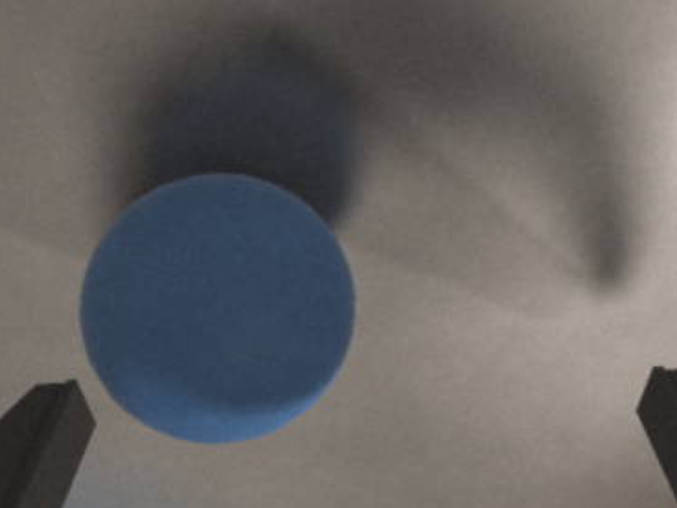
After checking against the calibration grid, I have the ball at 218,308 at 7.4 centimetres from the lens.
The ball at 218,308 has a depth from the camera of 7.4 centimetres.
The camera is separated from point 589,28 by 8.4 centimetres.
